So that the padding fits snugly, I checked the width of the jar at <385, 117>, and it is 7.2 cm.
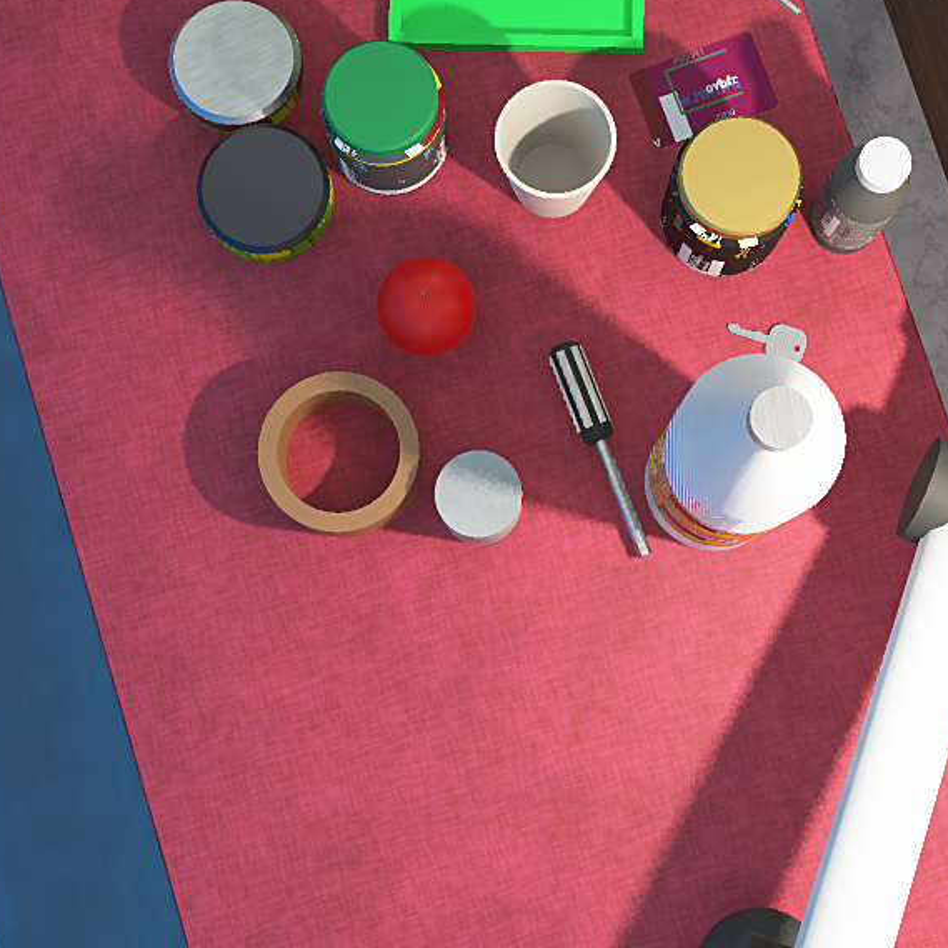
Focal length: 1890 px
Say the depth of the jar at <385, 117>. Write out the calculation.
Physical span ≈ 7.2 cm (your figure)
Edges: (328, 136), (442, 98)
Apparent span = √((442 - 328)² + (136 - 98)²) = 120 px
Depth = focal length × physical span / apparent span = 1890 × 7.2 / 120 = 113.4 cm
